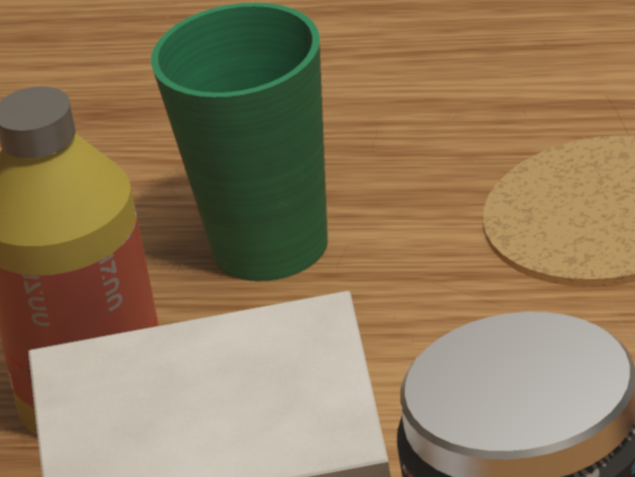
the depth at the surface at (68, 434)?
1.5 m
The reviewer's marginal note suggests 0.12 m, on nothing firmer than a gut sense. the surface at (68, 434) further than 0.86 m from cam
Yes
